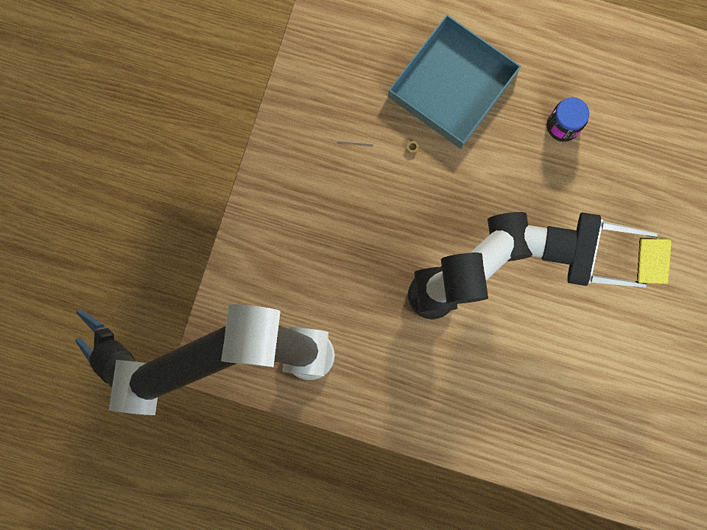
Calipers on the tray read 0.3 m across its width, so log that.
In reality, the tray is 0.3 m wide.
